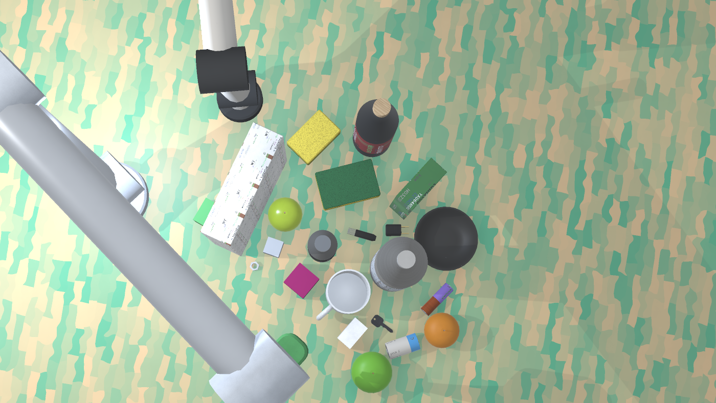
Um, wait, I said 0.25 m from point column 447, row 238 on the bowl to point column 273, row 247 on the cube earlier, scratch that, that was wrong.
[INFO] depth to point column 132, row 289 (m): 2.02
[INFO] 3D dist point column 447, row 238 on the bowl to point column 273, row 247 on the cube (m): 0.34
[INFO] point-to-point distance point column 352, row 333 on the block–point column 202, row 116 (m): 0.52
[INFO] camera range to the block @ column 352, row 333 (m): 1.99
